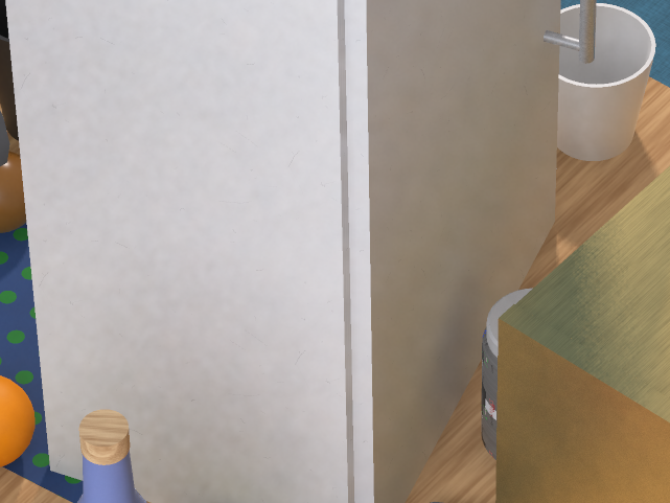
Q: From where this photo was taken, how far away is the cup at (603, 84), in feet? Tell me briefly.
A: Close to 10.7ft.
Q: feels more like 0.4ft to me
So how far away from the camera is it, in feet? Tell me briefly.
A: 10.7ft from the camera.
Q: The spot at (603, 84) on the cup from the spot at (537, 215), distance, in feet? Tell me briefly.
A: Somewhere around 0.4ft.
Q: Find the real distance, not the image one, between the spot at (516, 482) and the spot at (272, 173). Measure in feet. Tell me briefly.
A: 0.8ft or so.
